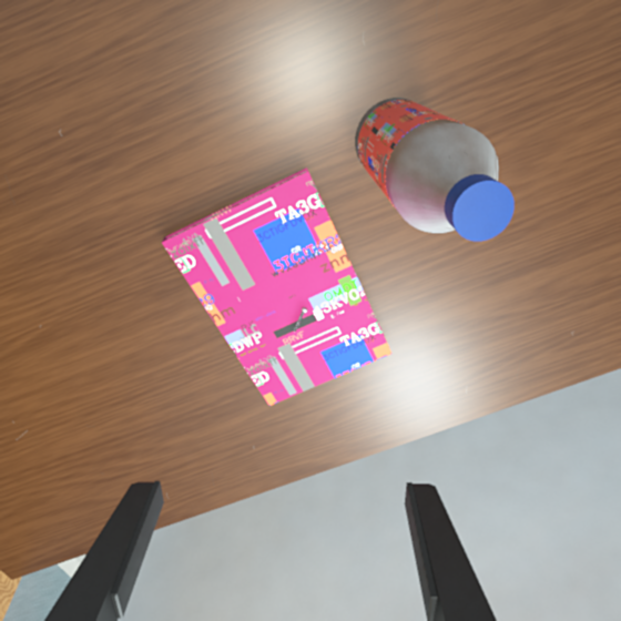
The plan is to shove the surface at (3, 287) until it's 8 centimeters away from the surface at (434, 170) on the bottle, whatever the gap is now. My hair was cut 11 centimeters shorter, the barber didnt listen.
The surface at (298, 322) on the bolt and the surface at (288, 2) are 25 centimeters apart.
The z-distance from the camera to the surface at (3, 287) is 44 centimeters.
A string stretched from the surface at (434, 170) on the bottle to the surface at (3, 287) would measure 38 centimeters.
